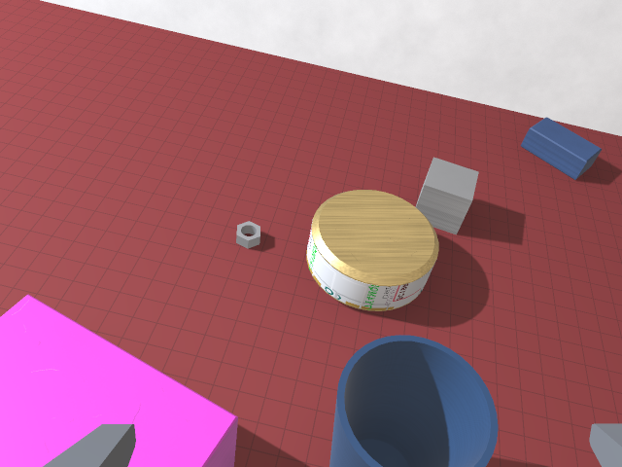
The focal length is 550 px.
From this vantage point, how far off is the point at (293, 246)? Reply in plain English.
The camera sees the point at (293, 246) at a depth of 38.6 cm.
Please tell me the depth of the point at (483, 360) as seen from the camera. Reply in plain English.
Relative to the camera, the point at (483, 360) sits at a depth of 34.2 cm.
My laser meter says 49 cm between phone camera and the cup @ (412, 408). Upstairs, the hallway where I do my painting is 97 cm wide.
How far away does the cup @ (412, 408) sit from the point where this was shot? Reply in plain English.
The camera is separated from the cup @ (412, 408) by 49 cm.
